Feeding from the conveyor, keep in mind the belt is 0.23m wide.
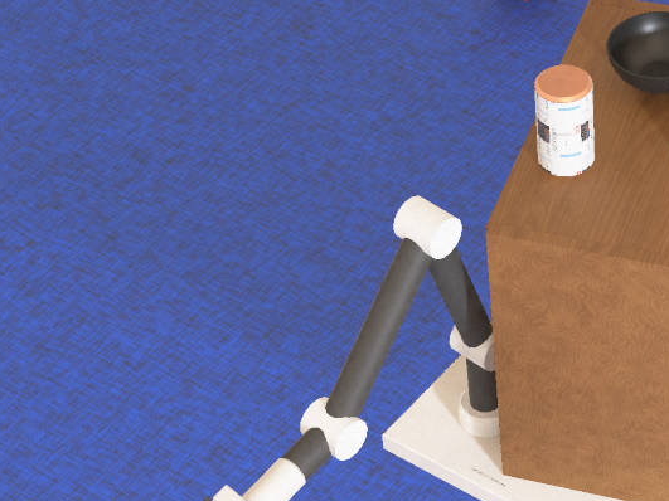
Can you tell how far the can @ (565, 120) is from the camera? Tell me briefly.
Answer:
Looks like 2.74m.
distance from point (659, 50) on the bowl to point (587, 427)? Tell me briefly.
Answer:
Roughly 0.47m.
